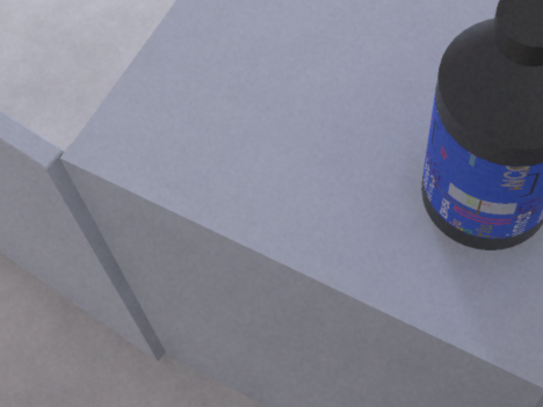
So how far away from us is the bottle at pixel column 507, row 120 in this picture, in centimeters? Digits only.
38.1
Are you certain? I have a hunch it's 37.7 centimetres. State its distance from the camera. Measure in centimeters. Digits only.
38.1
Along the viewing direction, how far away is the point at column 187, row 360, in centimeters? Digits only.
80.9
